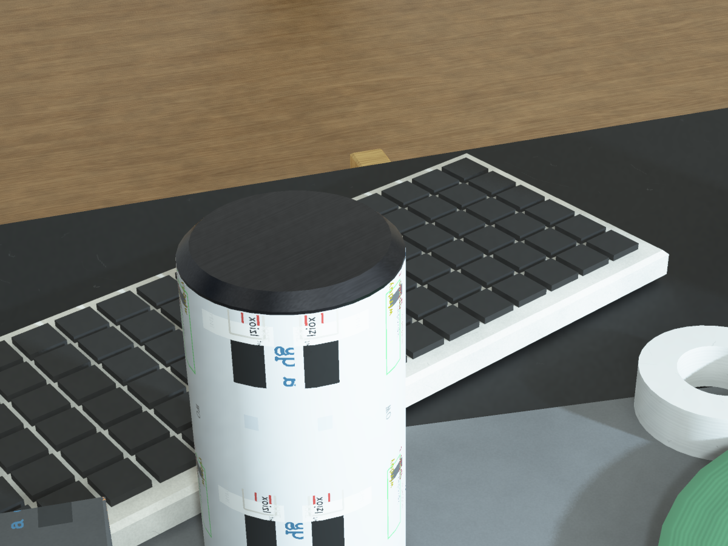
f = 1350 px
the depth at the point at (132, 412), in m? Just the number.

0.491

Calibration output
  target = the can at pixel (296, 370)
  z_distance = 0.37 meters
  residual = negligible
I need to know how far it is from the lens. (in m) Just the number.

0.37

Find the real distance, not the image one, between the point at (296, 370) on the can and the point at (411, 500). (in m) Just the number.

0.121

